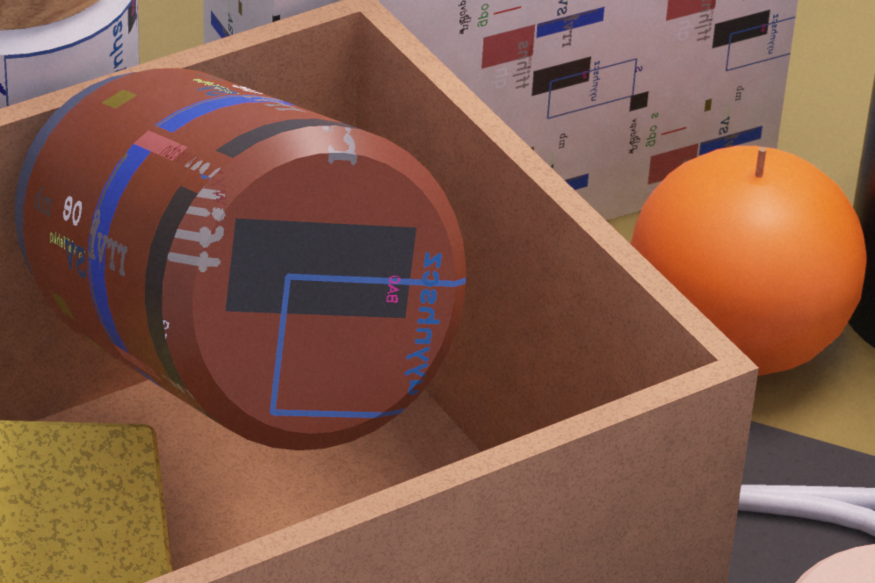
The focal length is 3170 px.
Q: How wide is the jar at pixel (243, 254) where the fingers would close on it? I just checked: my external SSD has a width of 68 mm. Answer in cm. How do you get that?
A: Distance from the camera ≈ 82.6 cm
Edges: (183, 401), (291, 104)
Size in the image = √((291 − 183)² + (401 − 104)²) = 316 px
True size = distance from the camera × size in the image / focal length = 82.6 × 316 / 3170 = 8.2 cm
